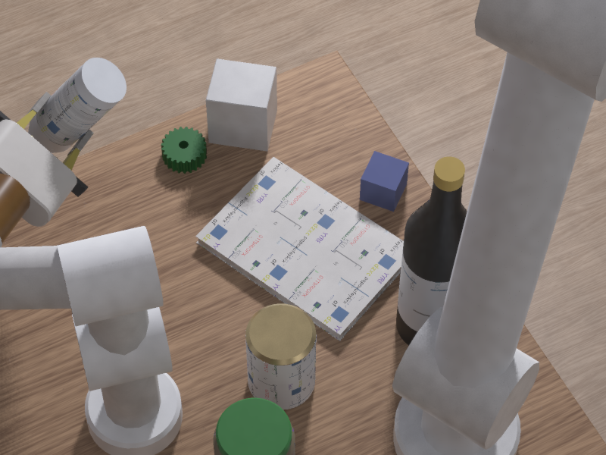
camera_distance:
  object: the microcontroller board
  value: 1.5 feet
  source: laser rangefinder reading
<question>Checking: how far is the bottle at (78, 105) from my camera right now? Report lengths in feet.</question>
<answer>5.9</answer>
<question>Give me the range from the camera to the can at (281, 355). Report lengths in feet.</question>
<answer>5.9</answer>
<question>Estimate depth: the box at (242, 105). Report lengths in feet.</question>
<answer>6.5</answer>
